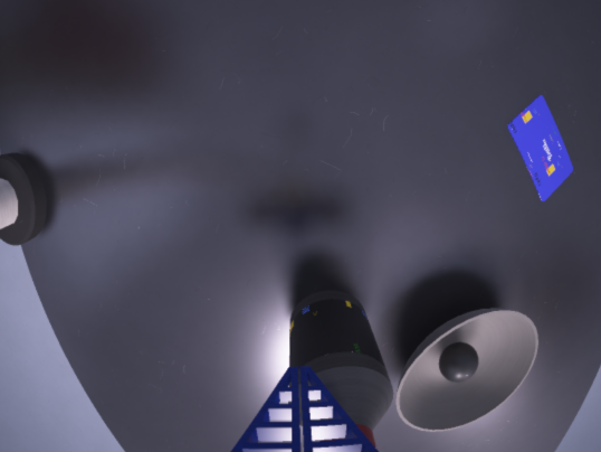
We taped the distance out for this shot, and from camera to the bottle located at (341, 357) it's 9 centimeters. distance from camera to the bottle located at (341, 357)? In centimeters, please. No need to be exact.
9 centimeters.

